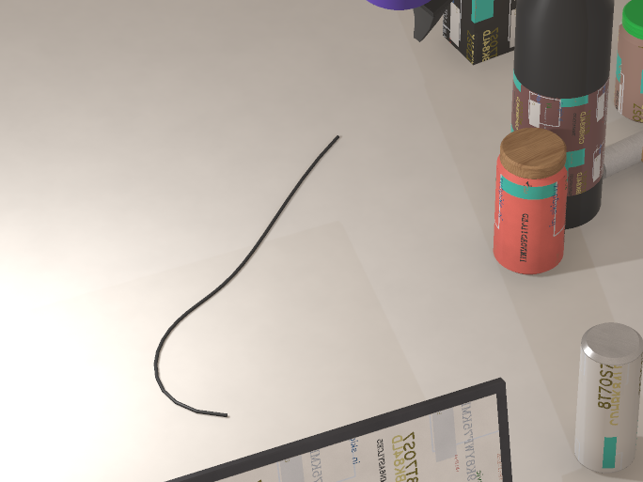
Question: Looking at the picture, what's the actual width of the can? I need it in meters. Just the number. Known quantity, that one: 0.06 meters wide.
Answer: 0.06

